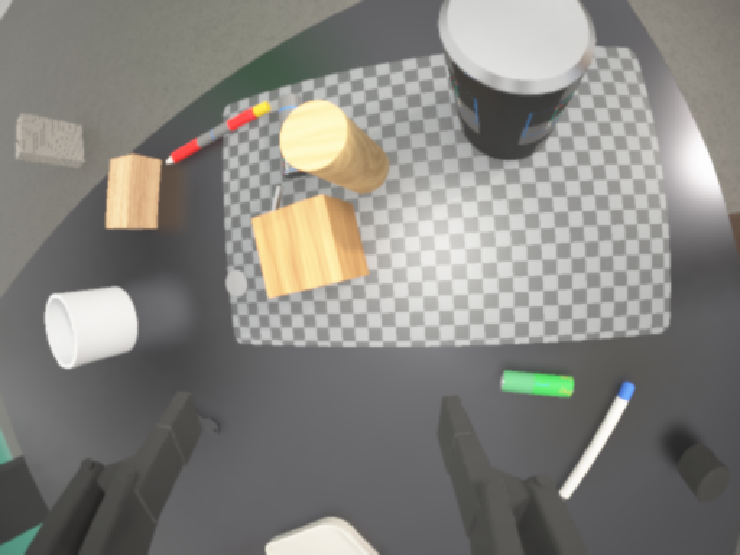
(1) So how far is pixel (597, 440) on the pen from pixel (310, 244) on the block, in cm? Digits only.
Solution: 24.4
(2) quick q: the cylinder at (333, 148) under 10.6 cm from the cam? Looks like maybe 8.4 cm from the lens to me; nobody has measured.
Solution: No
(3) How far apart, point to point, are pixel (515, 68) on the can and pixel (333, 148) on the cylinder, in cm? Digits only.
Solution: 9.5
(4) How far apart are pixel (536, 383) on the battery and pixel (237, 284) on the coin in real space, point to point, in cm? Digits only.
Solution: 24.3
